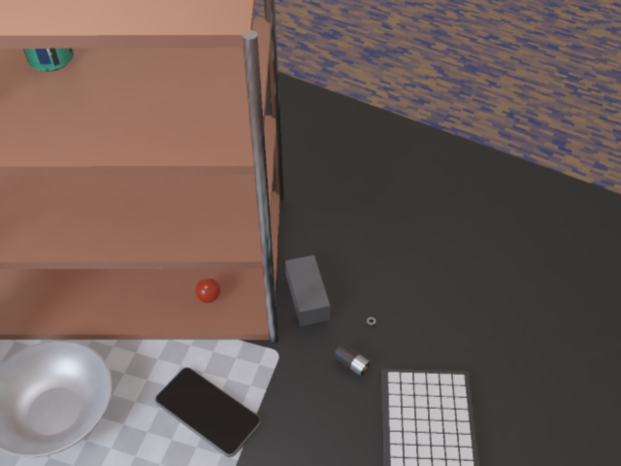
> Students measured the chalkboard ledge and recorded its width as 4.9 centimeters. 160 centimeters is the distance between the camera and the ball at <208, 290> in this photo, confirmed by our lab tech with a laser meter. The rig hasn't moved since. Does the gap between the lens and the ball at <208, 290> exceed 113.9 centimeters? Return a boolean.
true
